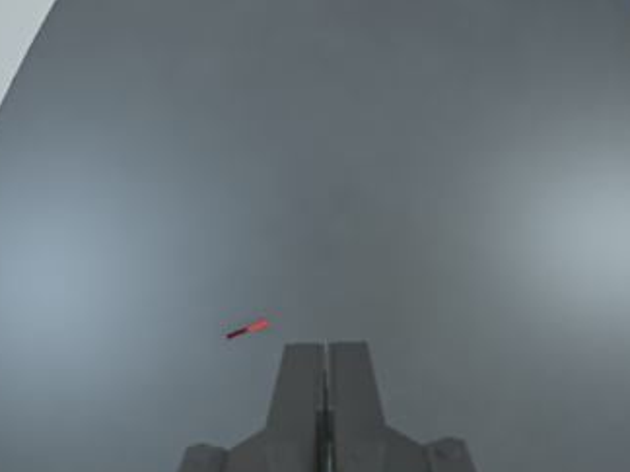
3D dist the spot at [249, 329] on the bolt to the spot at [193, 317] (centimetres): 2.9
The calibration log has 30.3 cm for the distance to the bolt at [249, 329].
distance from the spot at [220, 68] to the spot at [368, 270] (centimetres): 13.4
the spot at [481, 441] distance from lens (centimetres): 33.6
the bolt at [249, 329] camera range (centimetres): 30.3
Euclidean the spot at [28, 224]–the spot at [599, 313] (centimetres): 34.4
